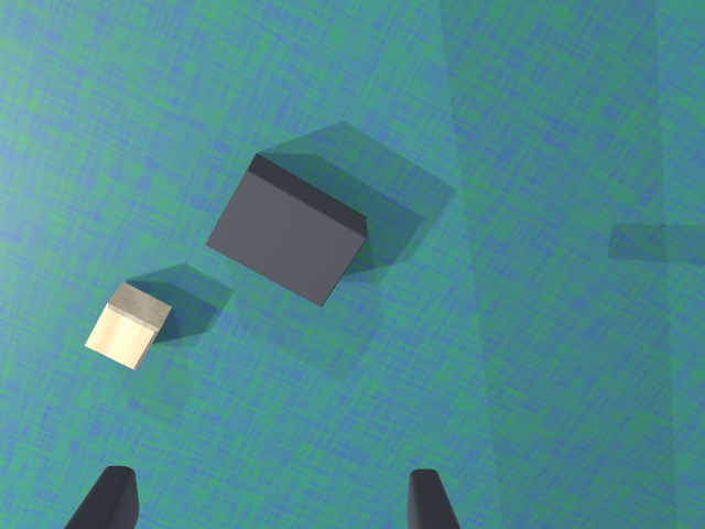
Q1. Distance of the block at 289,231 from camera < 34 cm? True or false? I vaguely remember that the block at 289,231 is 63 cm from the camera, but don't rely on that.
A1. True.

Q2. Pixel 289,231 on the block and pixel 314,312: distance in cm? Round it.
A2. About 5 cm.

